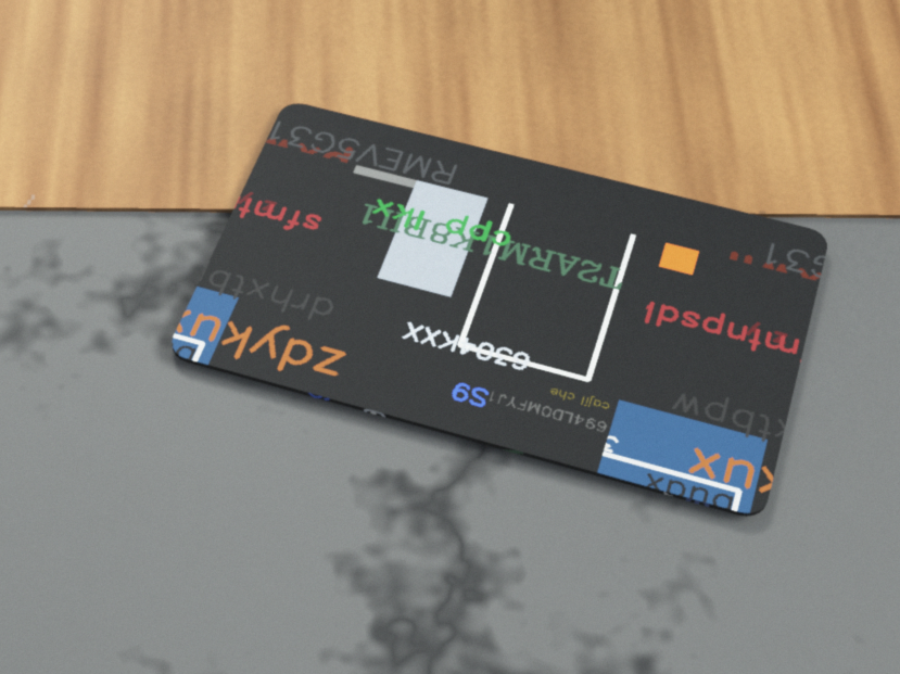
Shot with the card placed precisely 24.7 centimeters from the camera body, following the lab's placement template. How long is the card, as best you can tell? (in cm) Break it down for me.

Depth = 24.7 cm, as given
Opposite edges: (222, 233), (796, 377)
Size in pixels = √((796 - 222)² + (377 - 233)²) = 592 px
Focal length ≈ 2020 px
Actual size = depth · size in pixels / focal length = 24.7 · 592 / 2020 = 7.2 cm
